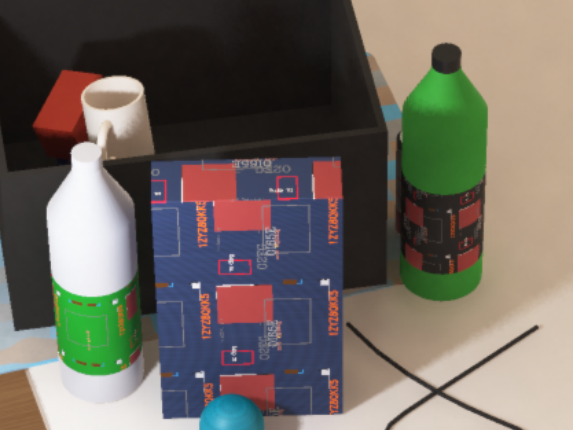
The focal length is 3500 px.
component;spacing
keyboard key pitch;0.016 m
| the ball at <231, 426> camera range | 3.52 m |
